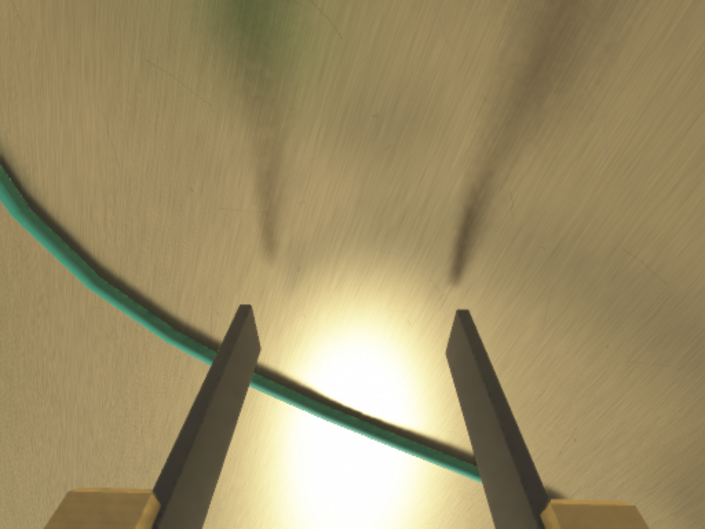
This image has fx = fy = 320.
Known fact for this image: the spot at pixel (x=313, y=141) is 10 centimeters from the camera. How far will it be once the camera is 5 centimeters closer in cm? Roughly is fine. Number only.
5
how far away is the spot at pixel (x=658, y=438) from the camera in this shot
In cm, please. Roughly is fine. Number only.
13
